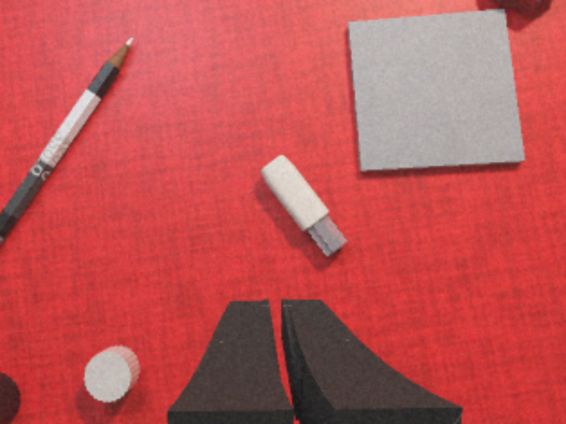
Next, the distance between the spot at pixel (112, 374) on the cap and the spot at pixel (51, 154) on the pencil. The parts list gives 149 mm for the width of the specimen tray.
about 107 mm

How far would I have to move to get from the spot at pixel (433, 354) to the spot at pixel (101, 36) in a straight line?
about 220 mm

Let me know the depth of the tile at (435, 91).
about 291 mm

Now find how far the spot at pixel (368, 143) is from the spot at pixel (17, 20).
about 191 mm

